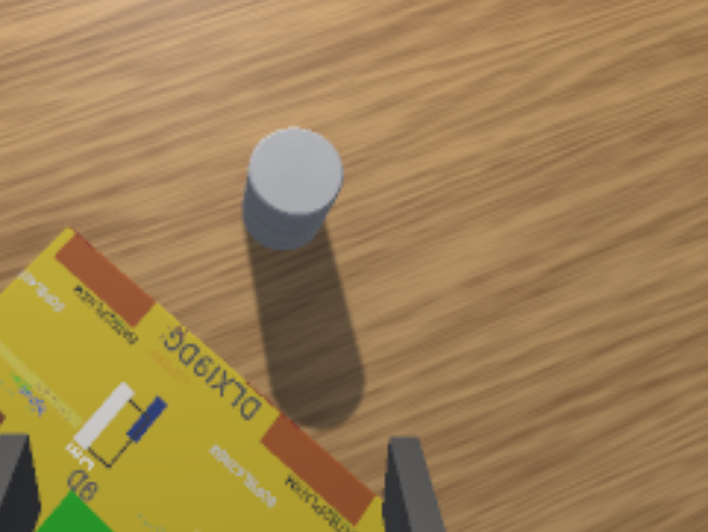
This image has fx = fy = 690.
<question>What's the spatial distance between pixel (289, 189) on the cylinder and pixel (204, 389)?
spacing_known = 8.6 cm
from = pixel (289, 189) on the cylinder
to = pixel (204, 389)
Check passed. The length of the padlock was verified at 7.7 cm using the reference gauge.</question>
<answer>The vector from pixel (289, 189) on the cylinder to pixel (204, 389) has a length of 8.6 cm.</answer>
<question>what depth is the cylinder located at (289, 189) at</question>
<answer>The distance from the camera to the cylinder located at (289, 189) is 27.5 cm.</answer>
